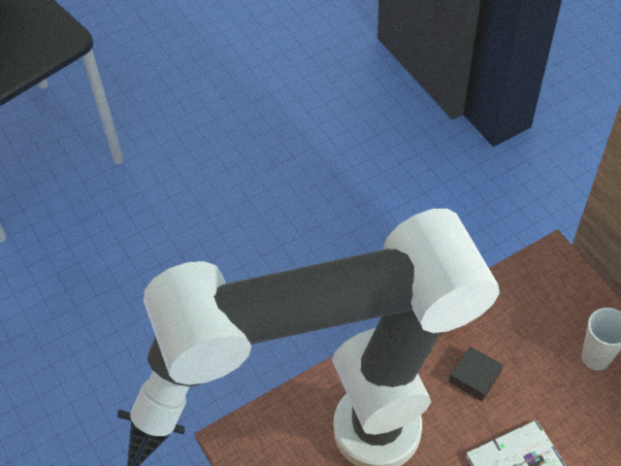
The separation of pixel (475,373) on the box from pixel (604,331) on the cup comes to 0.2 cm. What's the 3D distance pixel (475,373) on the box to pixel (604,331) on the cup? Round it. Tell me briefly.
It looks closer to 0.2 m, so I'd double-check that 0.2 cm.
